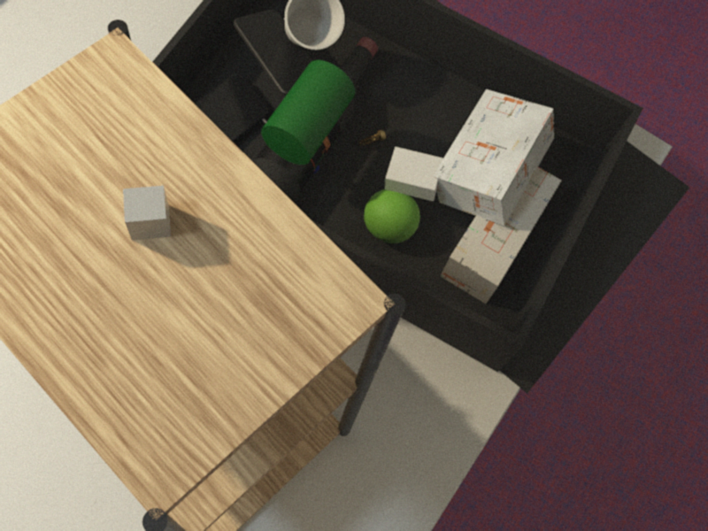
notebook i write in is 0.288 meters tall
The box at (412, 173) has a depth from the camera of 1.114 meters.
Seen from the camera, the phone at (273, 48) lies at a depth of 1.181 meters.
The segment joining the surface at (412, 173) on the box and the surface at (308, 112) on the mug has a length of 0.166 meters.
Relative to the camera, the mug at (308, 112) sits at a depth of 1.042 meters.
